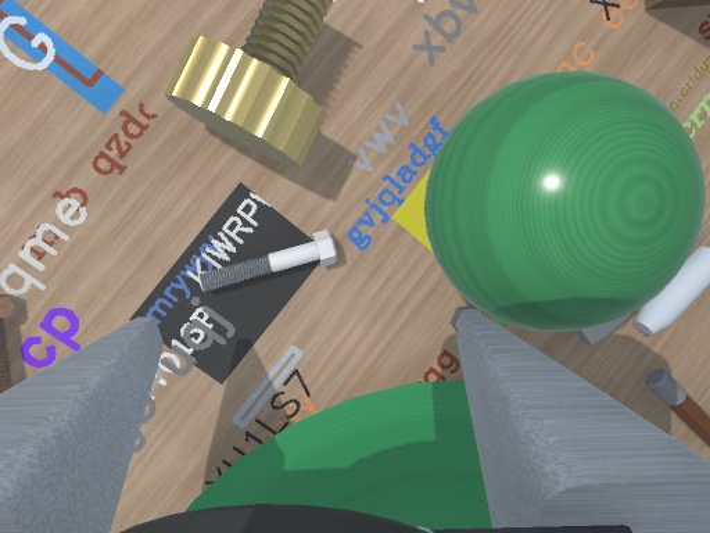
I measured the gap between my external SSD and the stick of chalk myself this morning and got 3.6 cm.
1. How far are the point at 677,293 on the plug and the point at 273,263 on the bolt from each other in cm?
About 14 cm.
